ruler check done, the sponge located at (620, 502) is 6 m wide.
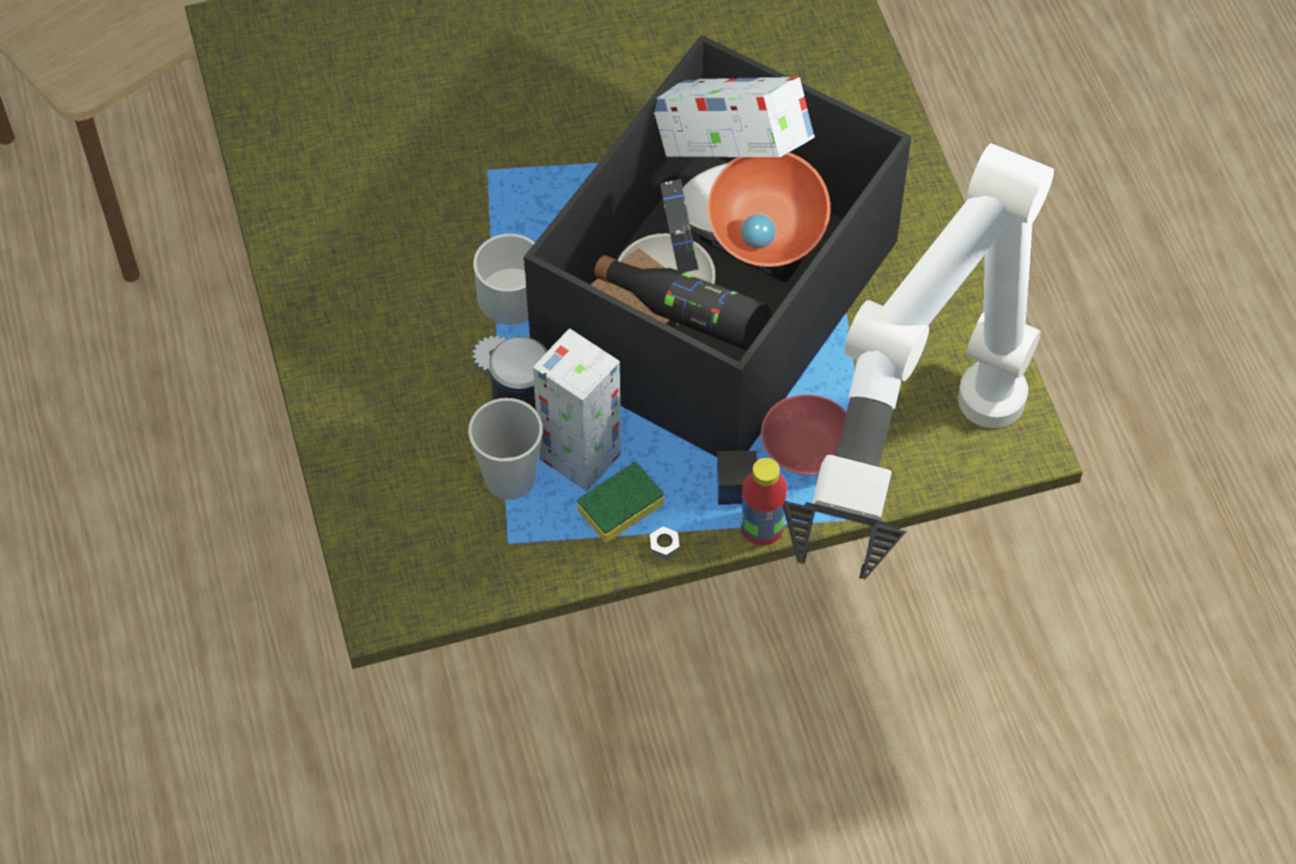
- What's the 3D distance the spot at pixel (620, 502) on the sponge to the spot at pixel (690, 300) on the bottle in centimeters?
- Approximately 25 centimeters.
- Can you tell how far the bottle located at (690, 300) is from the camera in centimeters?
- Approximately 308 centimeters.
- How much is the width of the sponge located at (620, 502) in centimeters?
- Roughly 6 centimeters. The 6 m figure must have the wrong number or unit.
